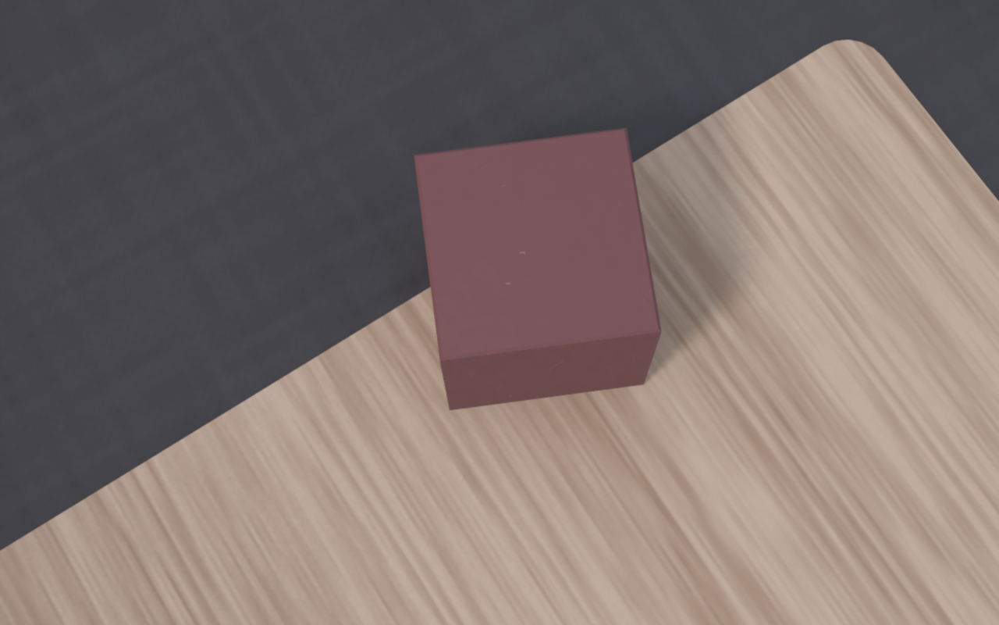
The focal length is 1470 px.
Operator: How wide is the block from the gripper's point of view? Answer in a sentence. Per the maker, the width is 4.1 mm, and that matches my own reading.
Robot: That 4.1 mm doesn't fit this picture. I'd estimate 4.1 centimeters.
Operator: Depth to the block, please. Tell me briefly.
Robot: Maybe 27.1 centimeters.
